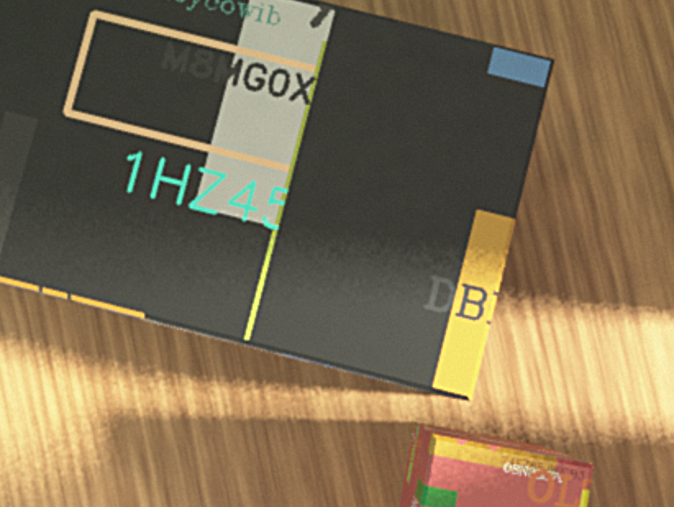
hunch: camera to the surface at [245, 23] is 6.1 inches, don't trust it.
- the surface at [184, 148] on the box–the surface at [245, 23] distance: 1 inch.
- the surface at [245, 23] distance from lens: 9.1 inches.
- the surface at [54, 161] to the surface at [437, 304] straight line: 2.9 inches.
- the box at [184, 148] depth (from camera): 9 inches.
